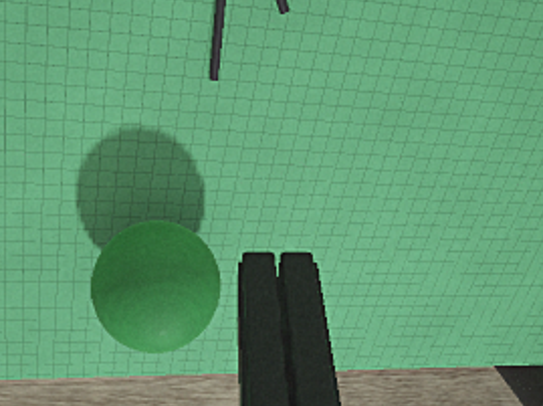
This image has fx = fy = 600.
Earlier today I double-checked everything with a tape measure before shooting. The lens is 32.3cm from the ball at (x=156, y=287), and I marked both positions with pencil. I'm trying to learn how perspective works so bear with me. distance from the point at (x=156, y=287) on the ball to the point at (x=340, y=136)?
14.9cm
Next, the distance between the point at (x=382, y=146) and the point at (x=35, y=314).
25.5cm
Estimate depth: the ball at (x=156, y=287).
32.3cm
